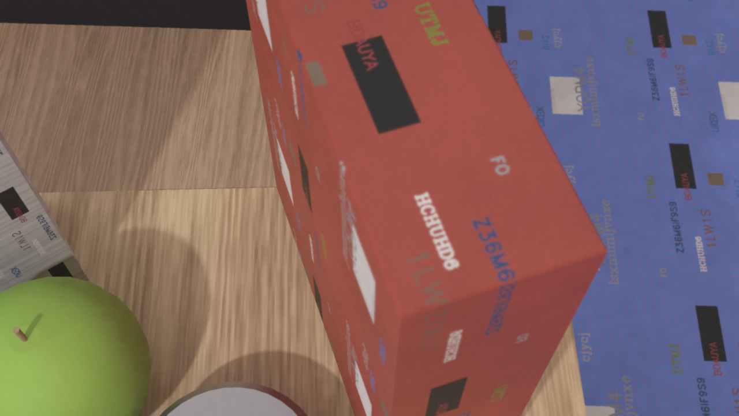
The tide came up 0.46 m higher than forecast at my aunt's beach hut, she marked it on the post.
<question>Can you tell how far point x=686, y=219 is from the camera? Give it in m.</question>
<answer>Somewhere near 1.24 m.</answer>
